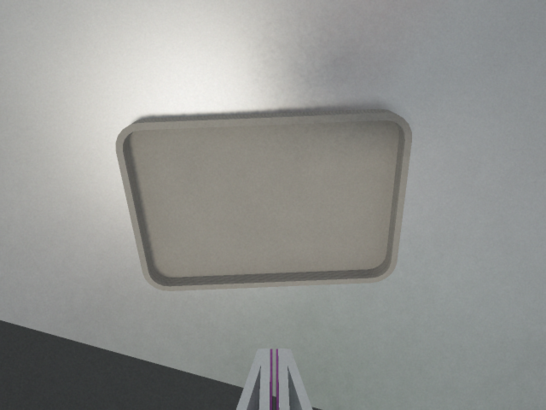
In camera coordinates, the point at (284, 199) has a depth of 27 centimetres.
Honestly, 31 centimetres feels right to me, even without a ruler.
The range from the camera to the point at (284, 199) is 27 centimetres.
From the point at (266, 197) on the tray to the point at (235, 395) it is 151 centimetres.
